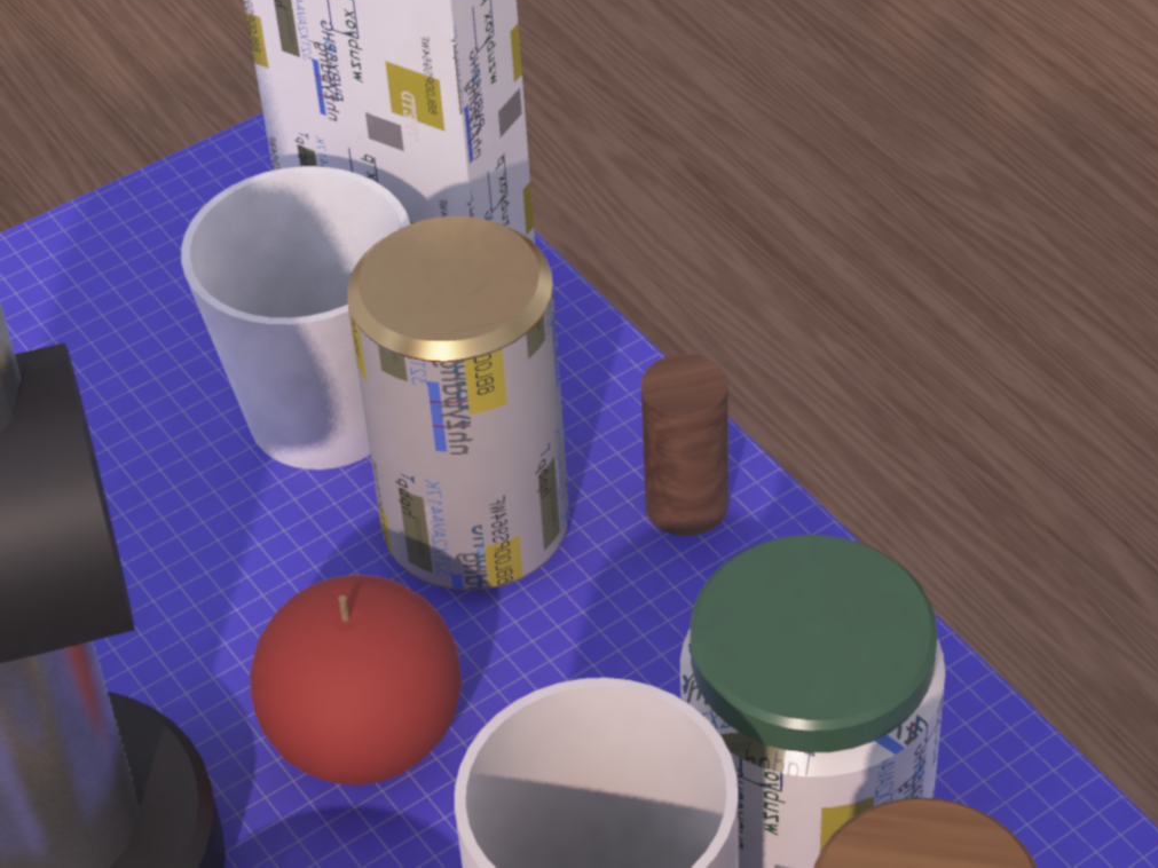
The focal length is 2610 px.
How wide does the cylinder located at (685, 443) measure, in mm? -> 29 millimetres
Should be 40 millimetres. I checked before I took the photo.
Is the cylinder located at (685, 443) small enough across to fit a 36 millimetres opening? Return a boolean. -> False
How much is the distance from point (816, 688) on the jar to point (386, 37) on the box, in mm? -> 396 millimetres
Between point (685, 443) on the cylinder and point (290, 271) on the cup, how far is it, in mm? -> 234 millimetres
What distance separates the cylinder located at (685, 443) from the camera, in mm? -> 1217 millimetres
